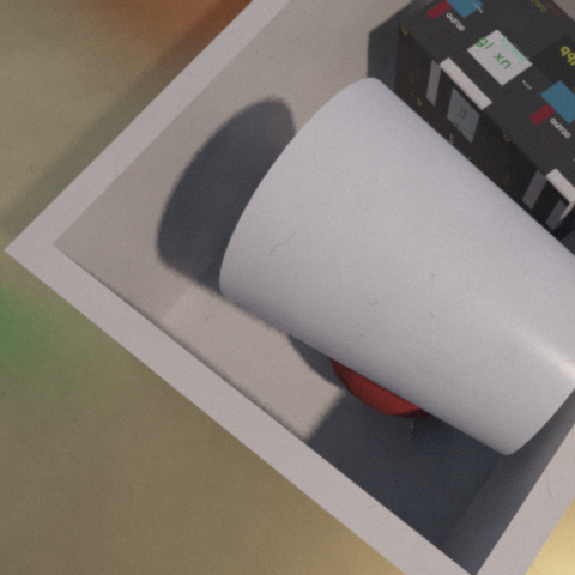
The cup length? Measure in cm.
10.5 centimeters
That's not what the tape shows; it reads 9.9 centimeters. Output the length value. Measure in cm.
9.9 centimeters
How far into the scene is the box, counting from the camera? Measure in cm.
28.6 centimeters
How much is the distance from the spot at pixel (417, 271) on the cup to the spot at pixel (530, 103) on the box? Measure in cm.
14 centimeters
